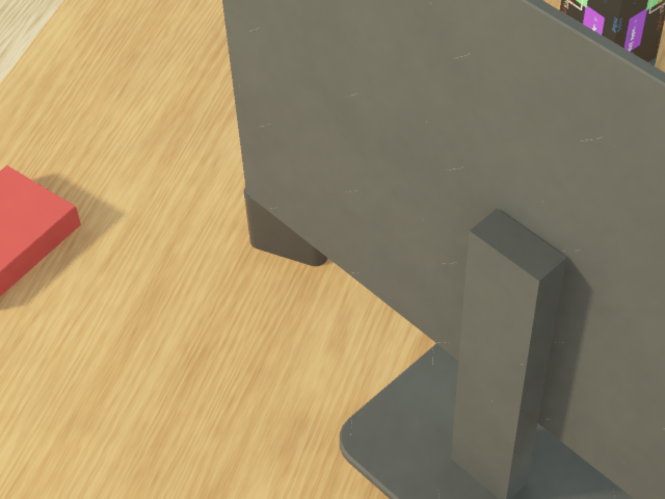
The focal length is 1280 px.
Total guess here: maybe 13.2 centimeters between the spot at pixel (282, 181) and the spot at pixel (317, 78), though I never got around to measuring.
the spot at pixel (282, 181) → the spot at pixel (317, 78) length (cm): 14.6
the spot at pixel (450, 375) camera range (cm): 102.4
